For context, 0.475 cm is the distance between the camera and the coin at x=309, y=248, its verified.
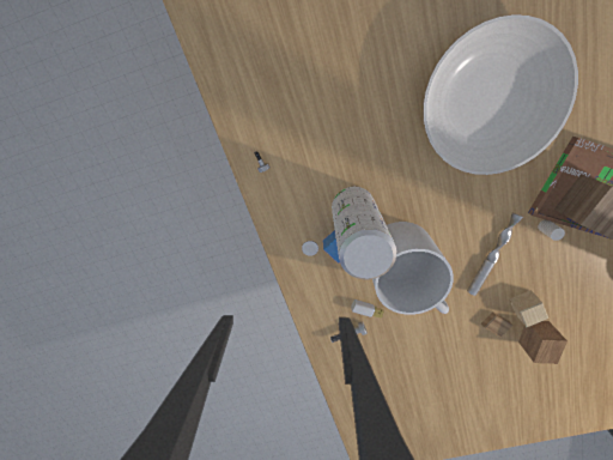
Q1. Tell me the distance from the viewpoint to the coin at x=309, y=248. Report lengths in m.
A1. I think there's been a mix-up: it looks like 0.475 m, not 0.475 cm.

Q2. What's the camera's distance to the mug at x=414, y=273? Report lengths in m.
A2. 0.487 m.

